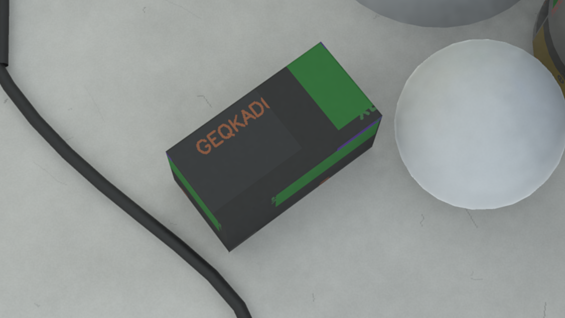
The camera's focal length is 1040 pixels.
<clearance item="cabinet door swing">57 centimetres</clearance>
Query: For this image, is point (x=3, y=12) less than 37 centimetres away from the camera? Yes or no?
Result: No
